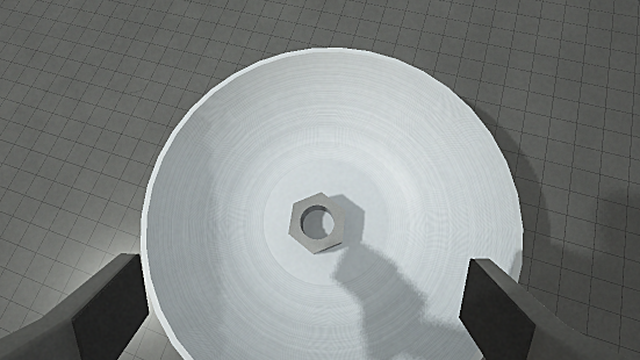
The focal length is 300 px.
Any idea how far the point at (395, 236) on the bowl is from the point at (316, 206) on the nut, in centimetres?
5
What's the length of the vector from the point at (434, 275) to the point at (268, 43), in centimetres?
21
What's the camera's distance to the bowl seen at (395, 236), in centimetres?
19
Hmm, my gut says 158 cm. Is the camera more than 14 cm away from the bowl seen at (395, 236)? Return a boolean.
True
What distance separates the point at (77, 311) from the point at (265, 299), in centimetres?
12
